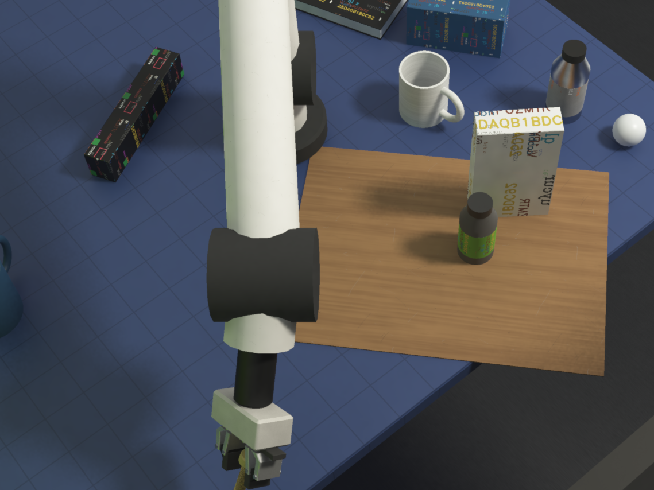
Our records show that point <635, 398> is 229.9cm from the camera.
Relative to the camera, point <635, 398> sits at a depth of 229.9cm.
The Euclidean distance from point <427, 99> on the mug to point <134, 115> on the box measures 39.1cm.
